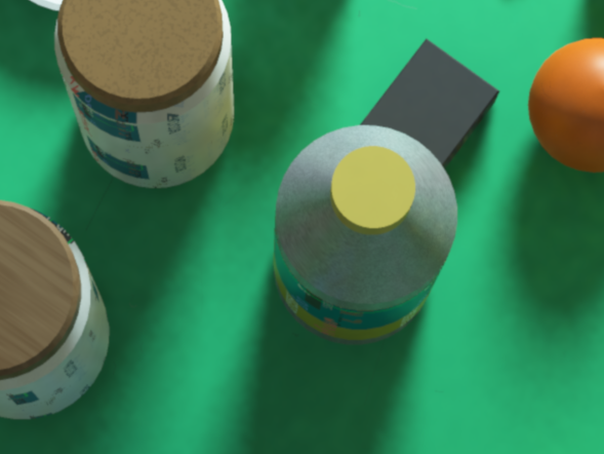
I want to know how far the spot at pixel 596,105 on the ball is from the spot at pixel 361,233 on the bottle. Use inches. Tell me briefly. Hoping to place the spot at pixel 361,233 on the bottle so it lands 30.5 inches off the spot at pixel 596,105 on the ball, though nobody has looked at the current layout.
My estimate is 6 inches.

